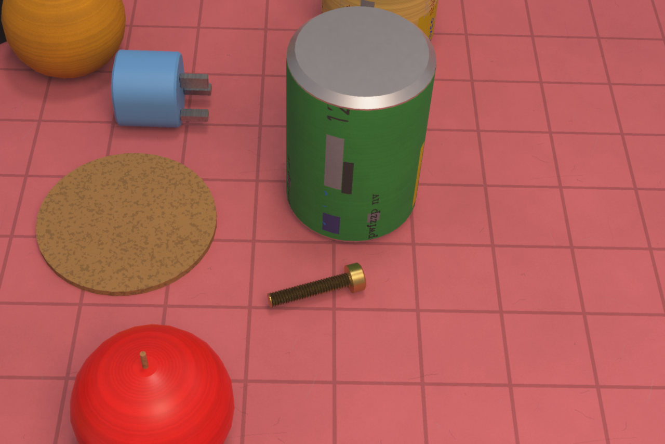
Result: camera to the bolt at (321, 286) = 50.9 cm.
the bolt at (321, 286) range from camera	50.9 cm.
